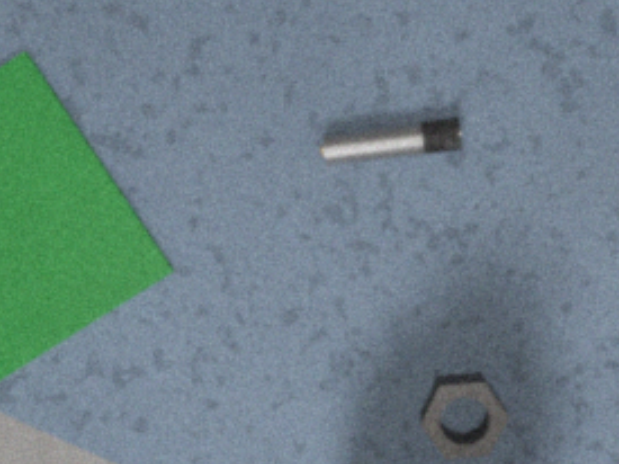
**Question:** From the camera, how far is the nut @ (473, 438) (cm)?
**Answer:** 33

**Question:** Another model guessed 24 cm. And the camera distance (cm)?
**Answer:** 33

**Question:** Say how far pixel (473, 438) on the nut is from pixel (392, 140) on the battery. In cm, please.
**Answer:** 10

